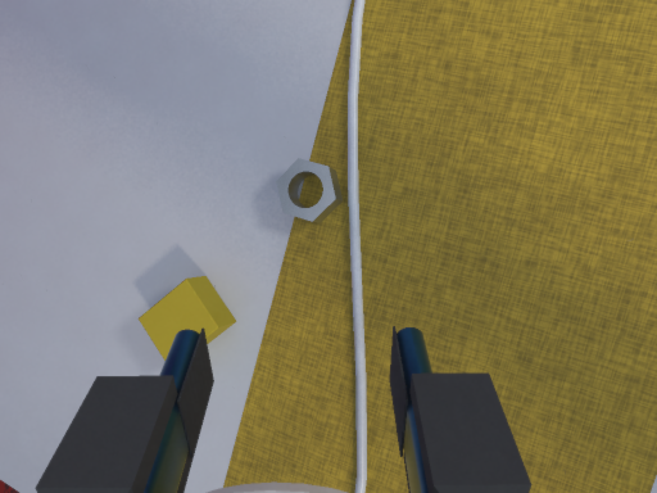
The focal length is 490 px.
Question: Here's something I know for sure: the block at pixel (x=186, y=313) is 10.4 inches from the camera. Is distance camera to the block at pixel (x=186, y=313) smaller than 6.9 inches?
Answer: No

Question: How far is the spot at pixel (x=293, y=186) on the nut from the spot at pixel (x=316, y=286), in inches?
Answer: About 2.2 inches

